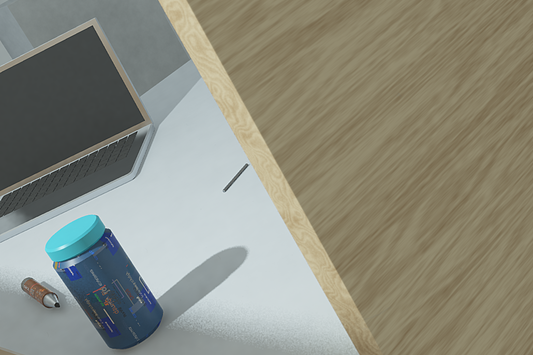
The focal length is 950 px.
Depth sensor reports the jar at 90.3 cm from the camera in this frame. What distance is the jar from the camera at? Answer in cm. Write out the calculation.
Depth ≈ 90.3 cm (from the question)
No estimate is needed, so the answer is 90.3 cm.
